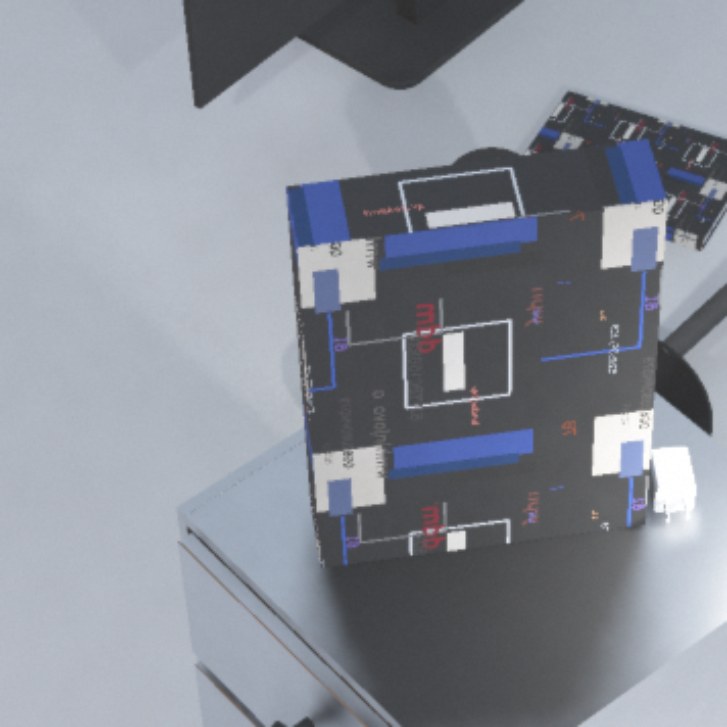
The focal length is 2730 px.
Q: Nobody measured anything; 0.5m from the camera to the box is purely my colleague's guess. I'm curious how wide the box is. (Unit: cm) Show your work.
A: Distance from the camera ~ 162.9 cm
Endpoints: (300, 377), (658, 330)
Size in the image = sqrt((658 - 300)**2 + (377 - 330)**2) = 361 px
Actual size = distance from the camera * size in the image / focal length = 162.9 * 361 / 2730 = 21.5 cm
